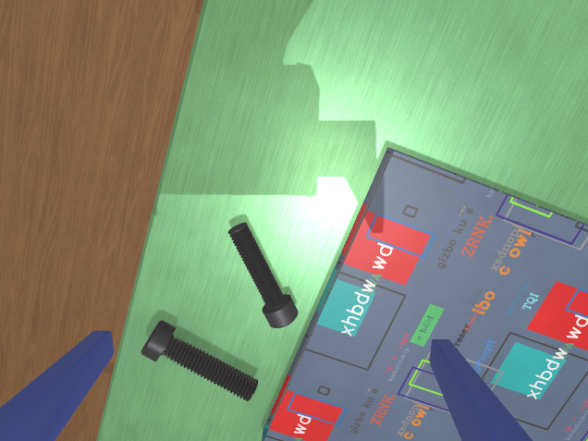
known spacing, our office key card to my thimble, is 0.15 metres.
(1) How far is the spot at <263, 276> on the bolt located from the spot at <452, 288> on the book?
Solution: 0.087 metres
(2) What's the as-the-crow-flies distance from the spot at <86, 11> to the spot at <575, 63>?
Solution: 0.91 metres
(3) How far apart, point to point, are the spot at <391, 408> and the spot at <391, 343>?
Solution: 0.038 metres
